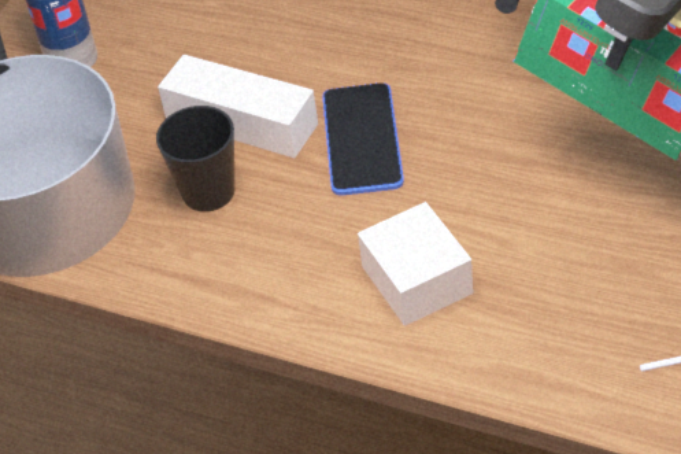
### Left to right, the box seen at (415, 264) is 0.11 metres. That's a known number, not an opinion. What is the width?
0.11 metres

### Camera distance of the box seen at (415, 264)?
About 1.69 metres

